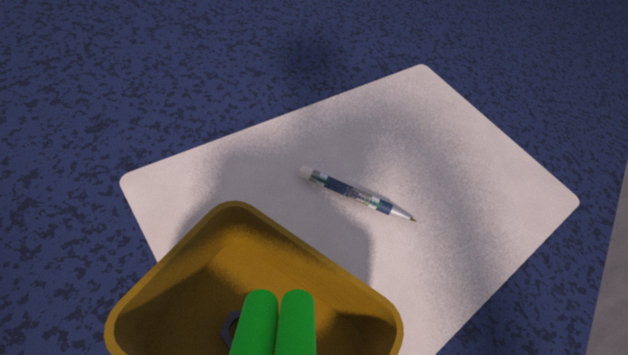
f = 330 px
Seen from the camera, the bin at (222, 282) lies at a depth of 253 mm.
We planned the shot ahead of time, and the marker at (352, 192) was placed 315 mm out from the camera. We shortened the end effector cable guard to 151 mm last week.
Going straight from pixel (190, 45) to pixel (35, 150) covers 205 mm.
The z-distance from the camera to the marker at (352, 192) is 315 mm.
